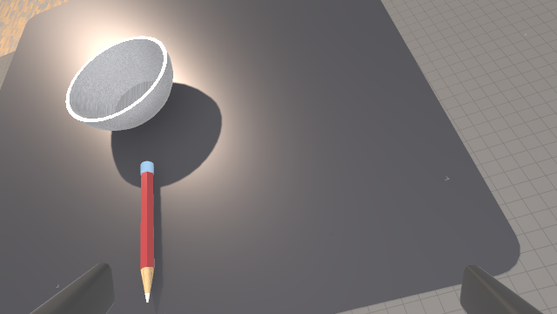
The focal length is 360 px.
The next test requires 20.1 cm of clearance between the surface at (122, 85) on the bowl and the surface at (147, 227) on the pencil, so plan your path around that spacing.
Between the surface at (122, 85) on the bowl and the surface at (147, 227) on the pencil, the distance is 15.2 cm.
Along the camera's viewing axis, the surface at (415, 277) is 18.4 cm out.
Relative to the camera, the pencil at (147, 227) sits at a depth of 23.6 cm.
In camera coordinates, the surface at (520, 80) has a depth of 22.6 cm.
